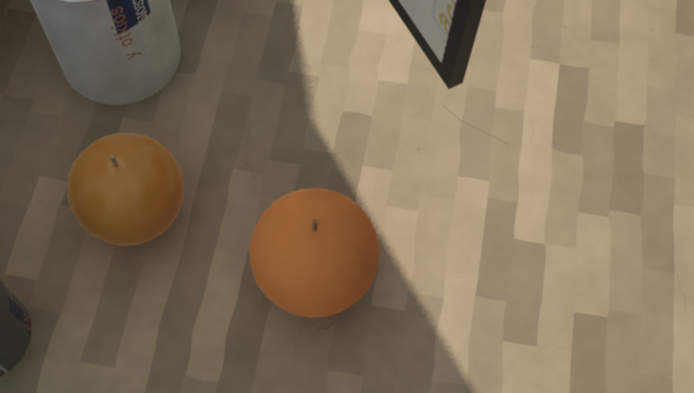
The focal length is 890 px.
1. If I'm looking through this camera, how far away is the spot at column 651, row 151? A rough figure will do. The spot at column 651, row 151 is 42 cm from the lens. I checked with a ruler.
The distance from the camera to the spot at column 651, row 151 is 42 cm.
